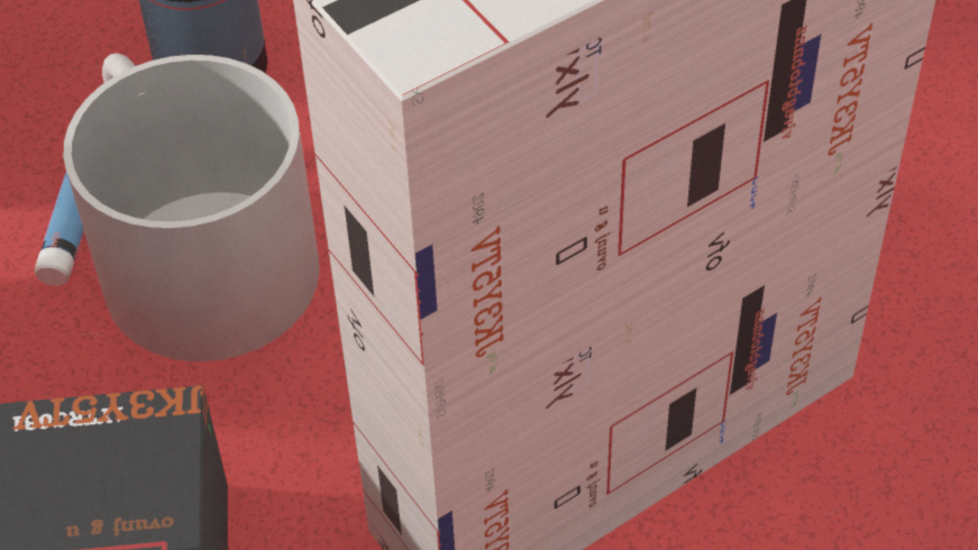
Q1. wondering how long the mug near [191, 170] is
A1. 12.4 cm

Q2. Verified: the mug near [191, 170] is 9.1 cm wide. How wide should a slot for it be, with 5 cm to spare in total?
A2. 14.1 cm

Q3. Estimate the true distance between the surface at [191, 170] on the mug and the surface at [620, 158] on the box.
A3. 32.7 cm

